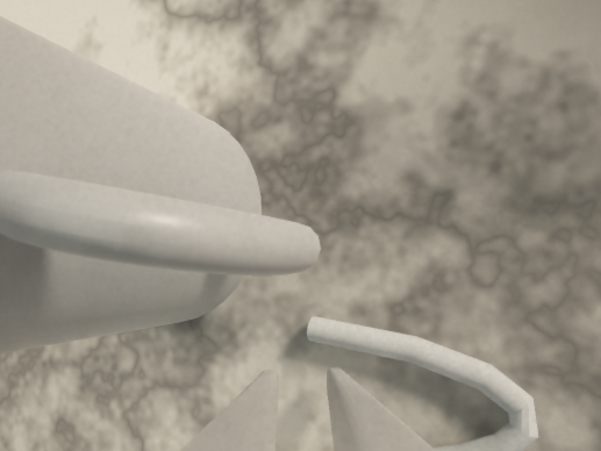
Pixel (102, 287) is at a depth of 9.9 centimetres.
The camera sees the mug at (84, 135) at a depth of 8.9 centimetres.
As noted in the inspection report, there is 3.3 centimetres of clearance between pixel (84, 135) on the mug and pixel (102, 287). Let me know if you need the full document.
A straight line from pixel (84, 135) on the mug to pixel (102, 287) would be 3.3 centimetres long.
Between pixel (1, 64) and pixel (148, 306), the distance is 6.7 centimetres.
